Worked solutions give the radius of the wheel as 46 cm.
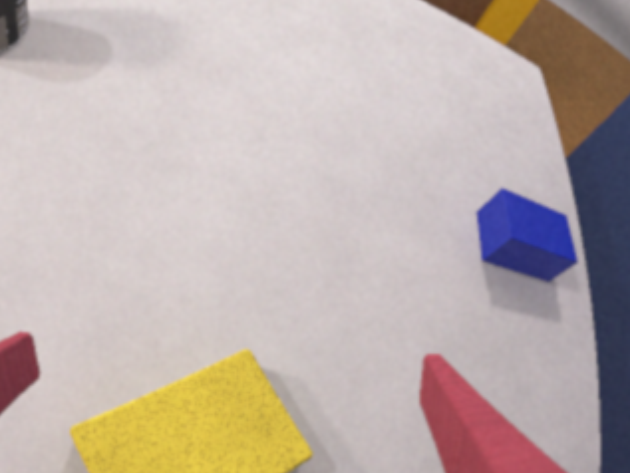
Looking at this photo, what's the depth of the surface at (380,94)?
43.8 cm

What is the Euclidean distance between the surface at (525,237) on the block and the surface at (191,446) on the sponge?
29.1 cm

